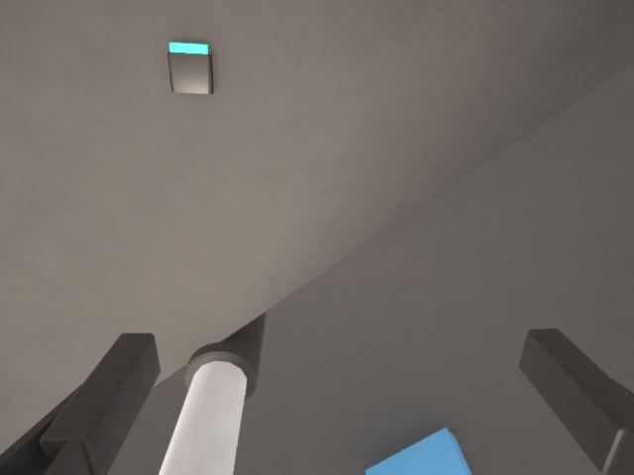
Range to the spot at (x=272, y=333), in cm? 159.9
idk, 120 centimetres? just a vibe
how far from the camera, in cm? 159.9
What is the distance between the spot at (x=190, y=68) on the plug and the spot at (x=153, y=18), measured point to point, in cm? 5.1
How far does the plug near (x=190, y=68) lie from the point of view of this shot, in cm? 33.3
